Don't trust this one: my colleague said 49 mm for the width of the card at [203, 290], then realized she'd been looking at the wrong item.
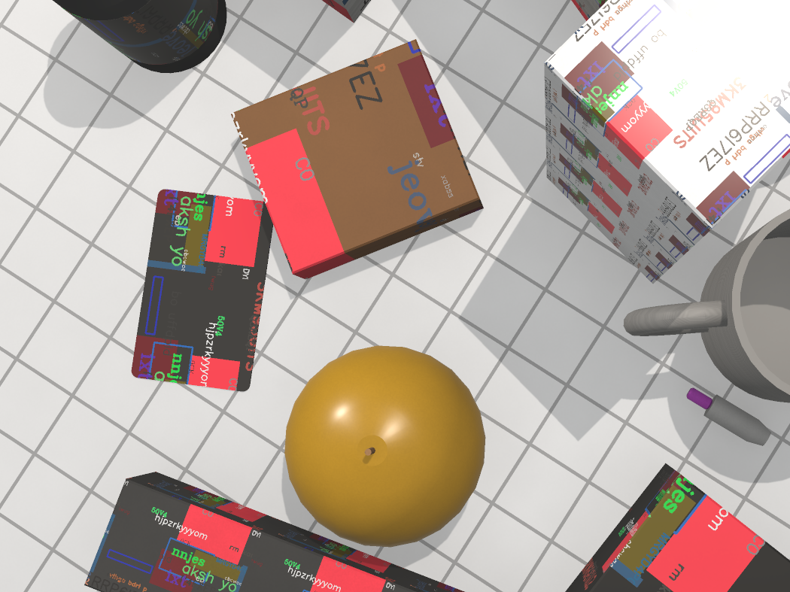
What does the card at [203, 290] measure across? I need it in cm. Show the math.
Depth ~ 53.6 cm
Endpoints: (144, 281), (261, 298)
Size in the image = sqrt((261 - 144)**2 + (298 - 281)**2) = 118 px
Focal length ~ 1190 px
Actual size = depth * size in the image / focal length = 53.6 * 118 / 1190 = 5.3 cm
